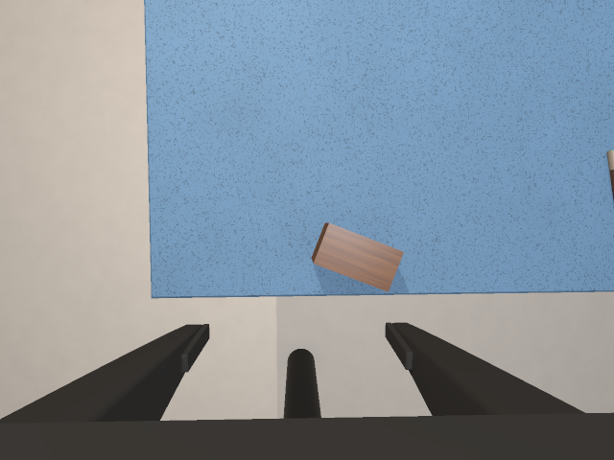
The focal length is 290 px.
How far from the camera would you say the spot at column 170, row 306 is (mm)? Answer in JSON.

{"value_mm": 944}

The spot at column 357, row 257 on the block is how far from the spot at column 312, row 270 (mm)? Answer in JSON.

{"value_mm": 51}

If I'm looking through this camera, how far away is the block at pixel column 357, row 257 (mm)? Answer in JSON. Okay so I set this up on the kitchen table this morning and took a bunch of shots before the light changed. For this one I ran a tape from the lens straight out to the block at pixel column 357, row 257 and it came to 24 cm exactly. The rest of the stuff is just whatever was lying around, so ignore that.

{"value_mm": 240}

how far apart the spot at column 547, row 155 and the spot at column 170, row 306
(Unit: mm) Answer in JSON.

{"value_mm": 1050}

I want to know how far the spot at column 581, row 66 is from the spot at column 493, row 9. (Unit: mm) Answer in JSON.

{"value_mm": 101}

